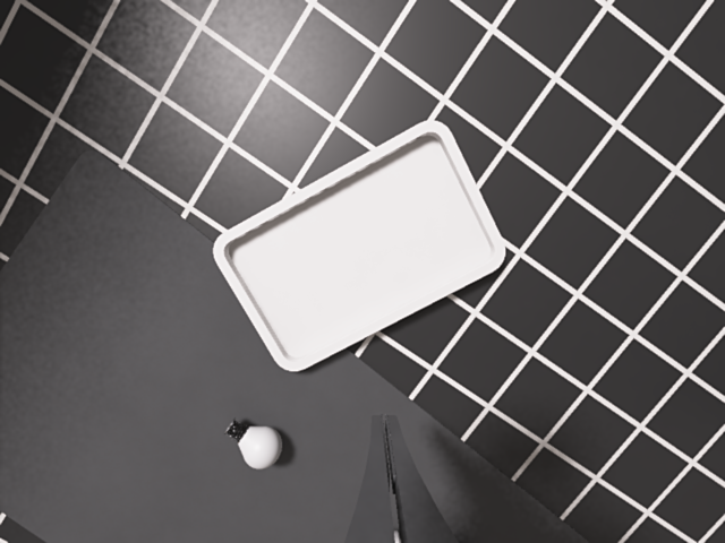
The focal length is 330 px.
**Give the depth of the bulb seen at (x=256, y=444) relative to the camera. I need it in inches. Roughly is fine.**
8 inches

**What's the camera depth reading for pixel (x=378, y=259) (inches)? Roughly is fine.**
8 inches

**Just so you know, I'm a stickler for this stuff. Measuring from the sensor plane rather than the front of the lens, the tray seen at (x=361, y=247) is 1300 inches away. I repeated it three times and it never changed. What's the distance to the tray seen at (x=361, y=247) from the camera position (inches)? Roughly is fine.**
1300 inches can't be right. It looks like about 8 inches.

